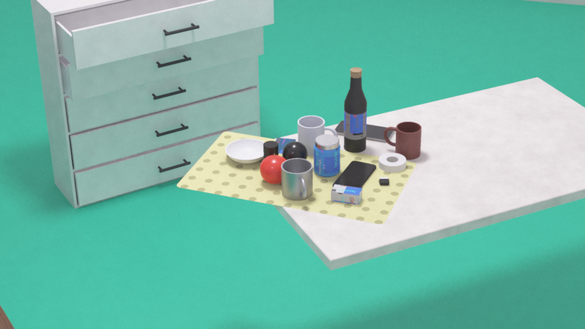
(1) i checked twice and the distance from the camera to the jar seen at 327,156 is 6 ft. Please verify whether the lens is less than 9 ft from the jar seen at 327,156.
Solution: yes
